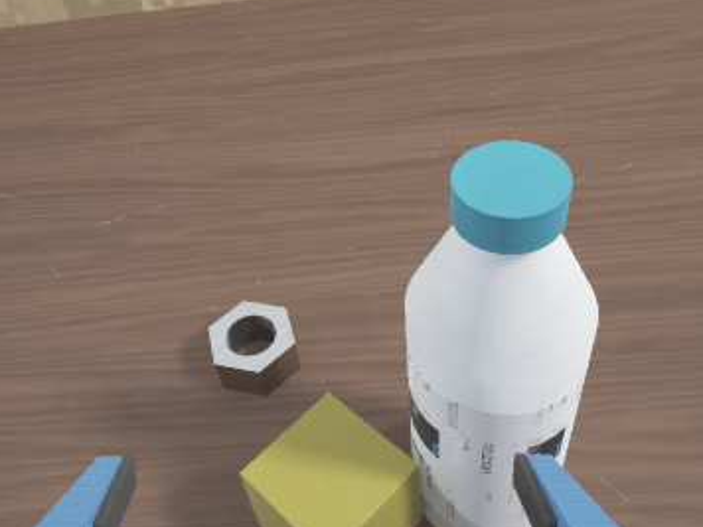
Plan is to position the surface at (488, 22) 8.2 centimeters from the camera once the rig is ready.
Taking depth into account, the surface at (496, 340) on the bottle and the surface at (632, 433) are 15.1 centimeters apart.
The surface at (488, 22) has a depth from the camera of 55.9 centimeters.
